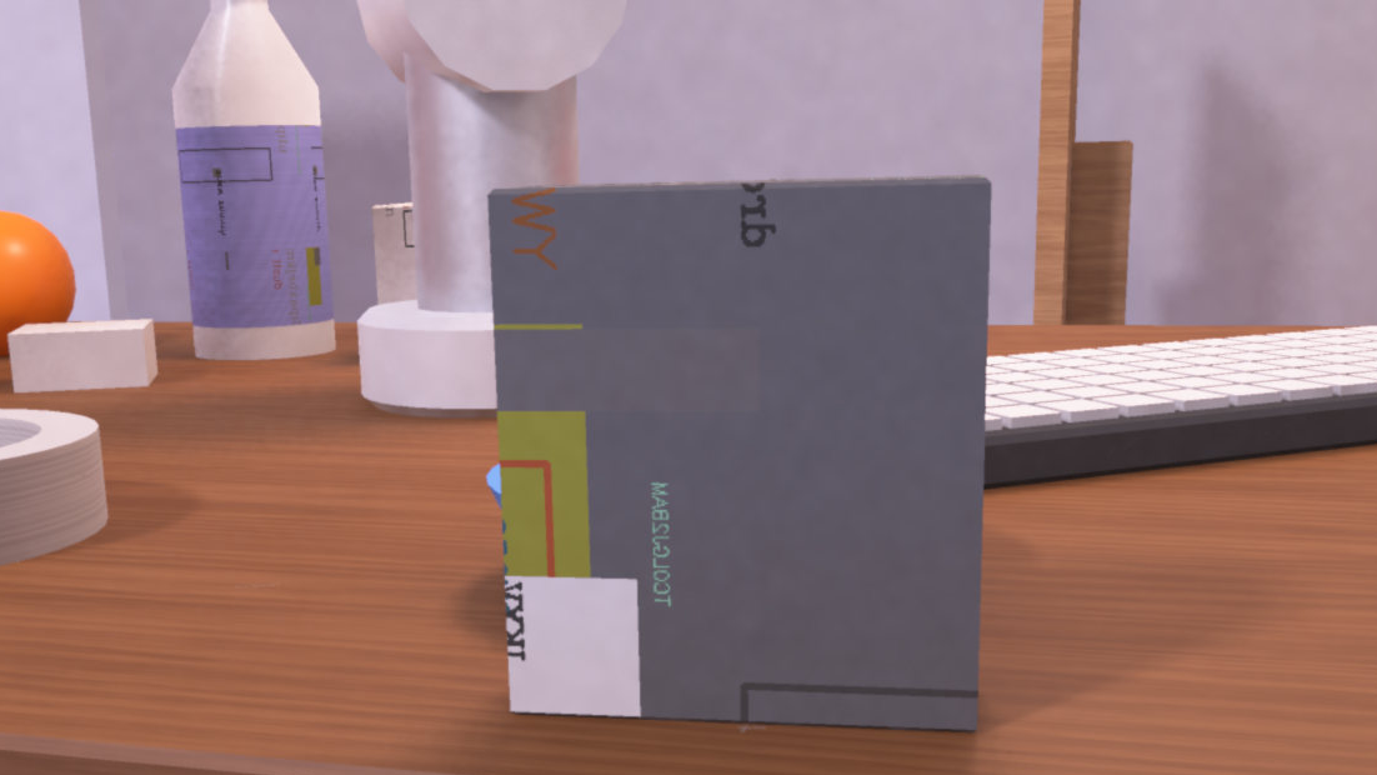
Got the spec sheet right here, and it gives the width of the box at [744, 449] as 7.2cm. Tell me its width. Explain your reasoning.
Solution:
True span ≈ 7.2 cm (given)
Answer: 7.2 cm
